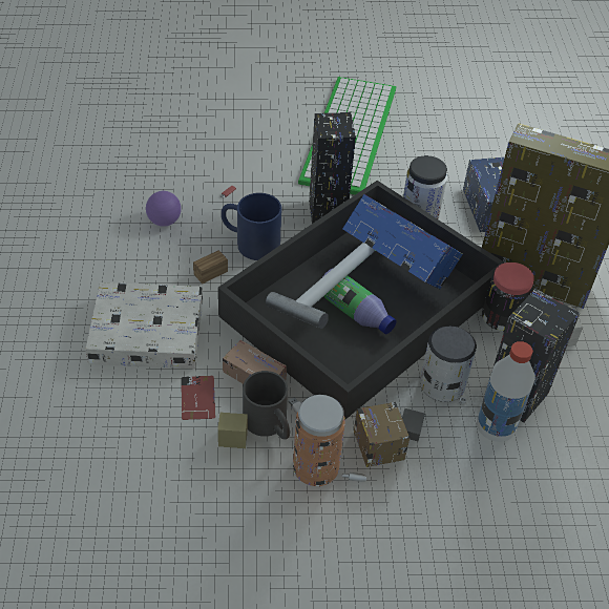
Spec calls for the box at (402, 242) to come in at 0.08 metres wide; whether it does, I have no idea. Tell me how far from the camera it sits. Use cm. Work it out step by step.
True size ≈ 7.1 cm
Edges: (391, 259), (413, 224)
Size in pixels = √((413 − 391)² + (259 − 224)²) = 41 px
Focal length ≈ 970 px
Distance = focal length × true size / size in pixels = 970 × 7.1 / 41 = 168.0 cm
